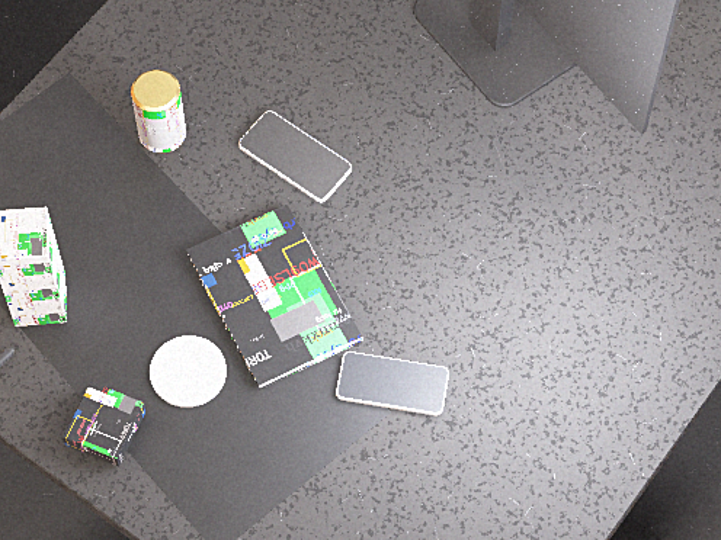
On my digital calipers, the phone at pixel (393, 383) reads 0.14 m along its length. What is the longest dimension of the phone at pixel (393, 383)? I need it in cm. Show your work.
Actual size ~ 14.0 cm (as stated)
There's nothing to calculate: the length is 14.0 cm.
